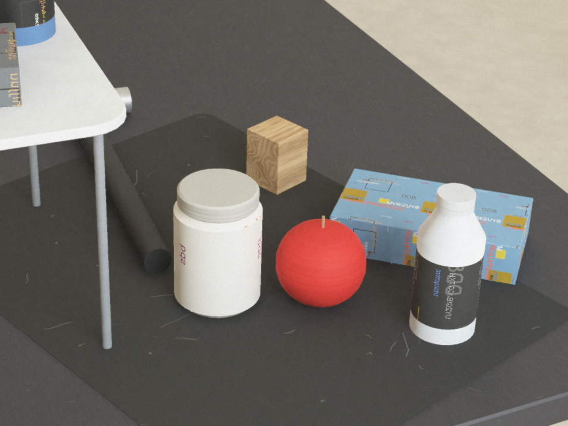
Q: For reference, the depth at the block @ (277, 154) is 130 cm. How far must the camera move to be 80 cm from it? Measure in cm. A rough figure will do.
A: 50
